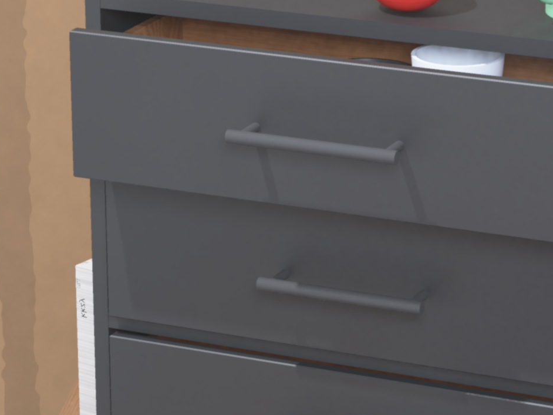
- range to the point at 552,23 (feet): 7.5
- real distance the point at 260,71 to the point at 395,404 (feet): 1
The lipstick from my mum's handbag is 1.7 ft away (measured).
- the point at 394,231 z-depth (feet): 7.6
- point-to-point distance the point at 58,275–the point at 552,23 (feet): 9.4
